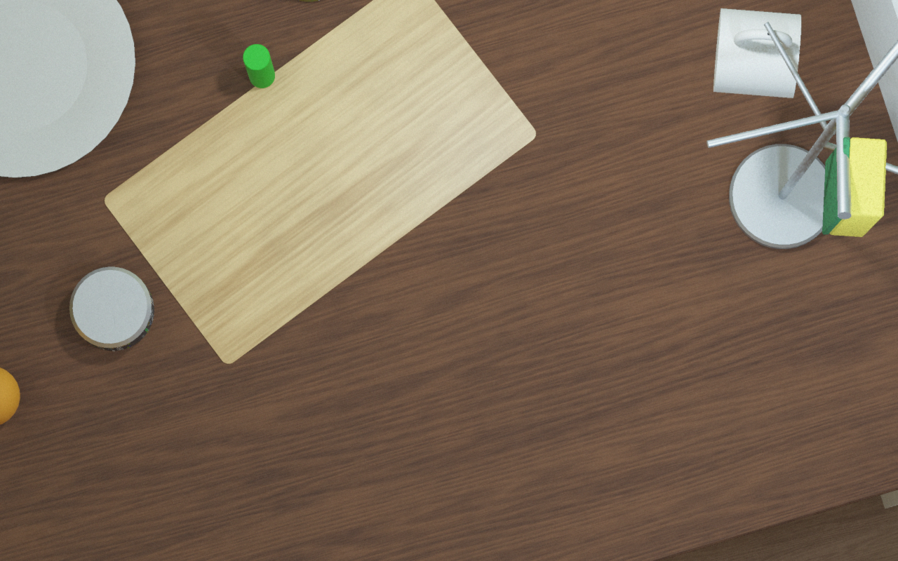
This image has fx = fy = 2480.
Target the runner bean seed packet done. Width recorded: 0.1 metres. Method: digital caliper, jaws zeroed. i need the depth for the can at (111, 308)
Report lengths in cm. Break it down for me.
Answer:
Actual size ≈ 8.8 cm
Edges: (82, 278), (141, 338)
Size in the image = √((141 - 82)² + (338 - 278)²) = 84 px
Depth = focal length · actual size / size in the image = 2480 · 8.8 / 84 = 259.8 cm
